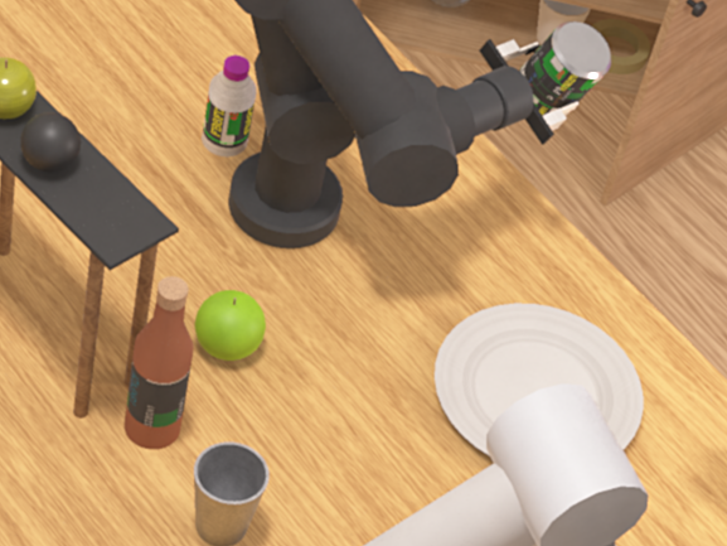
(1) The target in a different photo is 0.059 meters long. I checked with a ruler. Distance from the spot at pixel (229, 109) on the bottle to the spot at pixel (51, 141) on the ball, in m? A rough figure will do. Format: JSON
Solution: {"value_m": 0.4}
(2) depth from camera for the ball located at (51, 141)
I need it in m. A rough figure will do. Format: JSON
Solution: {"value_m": 2.3}
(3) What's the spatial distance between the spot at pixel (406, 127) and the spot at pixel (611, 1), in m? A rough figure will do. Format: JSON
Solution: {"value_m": 1.6}
